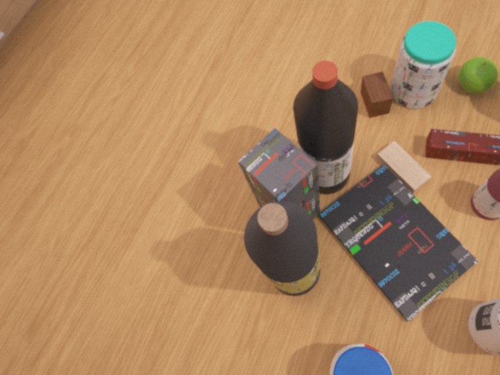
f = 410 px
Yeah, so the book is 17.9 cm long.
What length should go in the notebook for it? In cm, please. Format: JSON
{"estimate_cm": 17.9}
